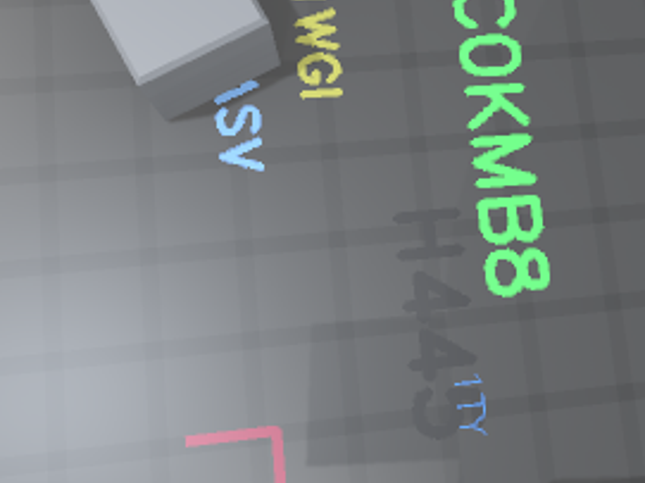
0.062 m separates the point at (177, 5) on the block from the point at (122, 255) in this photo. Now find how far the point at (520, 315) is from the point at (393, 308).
0.032 m
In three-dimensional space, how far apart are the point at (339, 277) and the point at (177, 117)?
0.058 m
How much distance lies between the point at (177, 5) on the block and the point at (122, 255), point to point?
0.062 m
